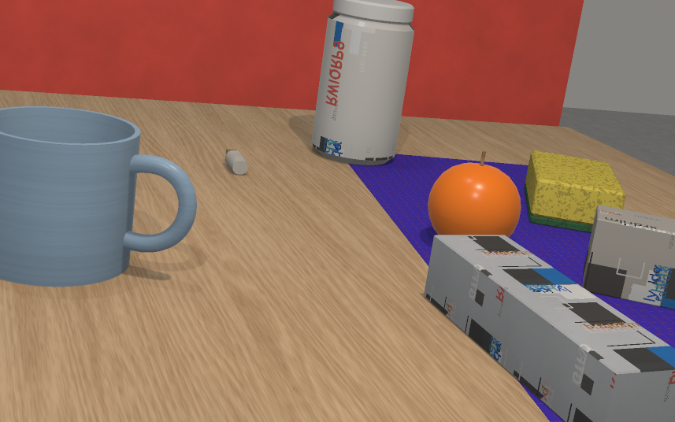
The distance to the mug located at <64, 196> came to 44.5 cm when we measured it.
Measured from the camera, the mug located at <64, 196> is 44.5 cm away.
